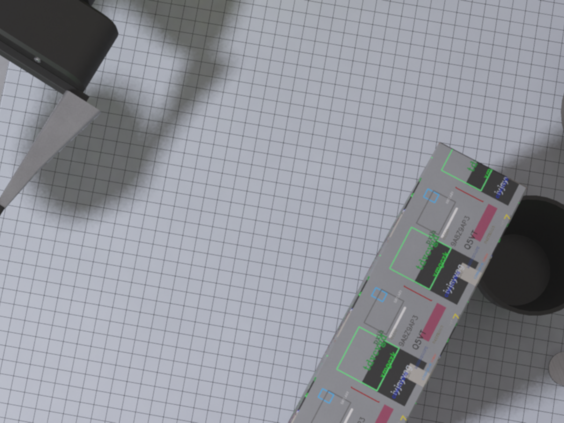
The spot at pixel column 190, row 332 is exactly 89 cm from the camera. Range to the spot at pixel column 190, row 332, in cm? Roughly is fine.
89

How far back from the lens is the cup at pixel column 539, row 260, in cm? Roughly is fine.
90

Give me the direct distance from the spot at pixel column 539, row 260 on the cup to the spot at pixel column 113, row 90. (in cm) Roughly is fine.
28

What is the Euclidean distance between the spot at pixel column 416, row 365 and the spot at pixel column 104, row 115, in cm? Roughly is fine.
33

